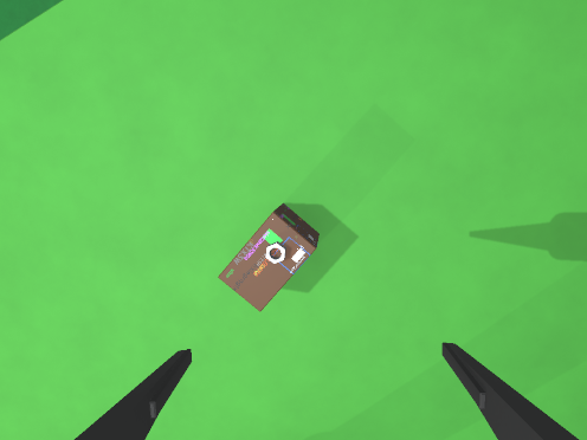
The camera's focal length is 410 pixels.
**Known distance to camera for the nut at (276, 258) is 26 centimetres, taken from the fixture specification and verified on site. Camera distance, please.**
26 centimetres

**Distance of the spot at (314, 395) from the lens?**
33.3 centimetres

